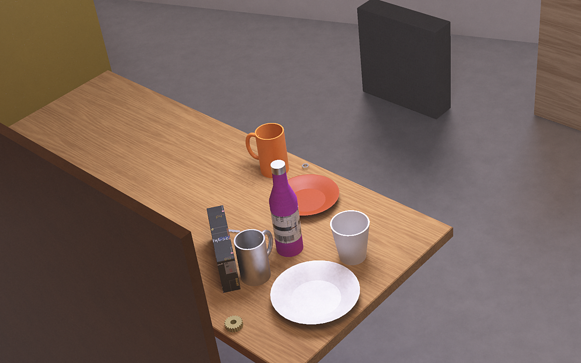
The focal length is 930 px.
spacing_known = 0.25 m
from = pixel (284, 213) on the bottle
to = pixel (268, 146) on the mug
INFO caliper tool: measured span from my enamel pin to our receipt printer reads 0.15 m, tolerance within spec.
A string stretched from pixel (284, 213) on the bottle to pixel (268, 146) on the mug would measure 0.25 m.
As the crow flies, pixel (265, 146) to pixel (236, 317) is 0.41 m.
